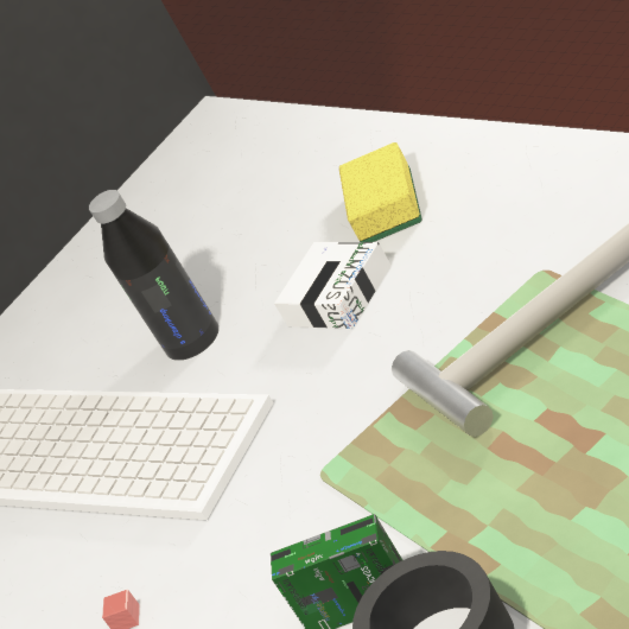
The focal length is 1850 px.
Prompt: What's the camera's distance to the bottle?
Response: About 1.63 metres.

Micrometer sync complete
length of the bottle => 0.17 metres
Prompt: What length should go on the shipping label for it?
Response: 0.17 metres.

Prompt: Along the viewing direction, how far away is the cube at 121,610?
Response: About 1.38 metres.

